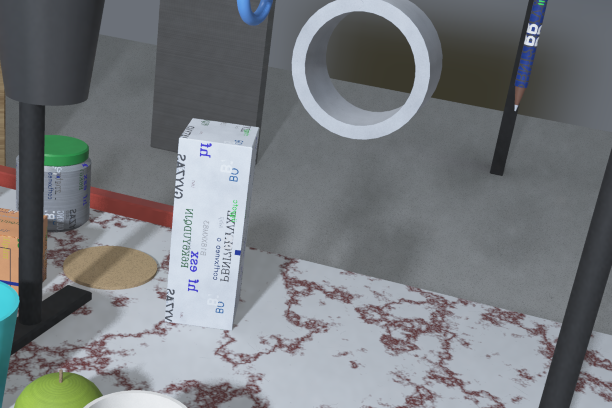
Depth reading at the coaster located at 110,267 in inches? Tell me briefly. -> The coaster located at 110,267 sits about 35.5 in away.
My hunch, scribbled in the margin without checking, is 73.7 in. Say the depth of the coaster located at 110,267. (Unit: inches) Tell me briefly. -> Roughly 35.5 in from the viewpoint.
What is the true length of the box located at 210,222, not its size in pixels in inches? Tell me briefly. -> Somewhere around 8.2 in.
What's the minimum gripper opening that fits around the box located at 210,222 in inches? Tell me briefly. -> It measures about 2.9 in.
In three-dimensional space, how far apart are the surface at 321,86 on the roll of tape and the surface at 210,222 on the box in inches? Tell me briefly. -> It comes to 9.9 in.
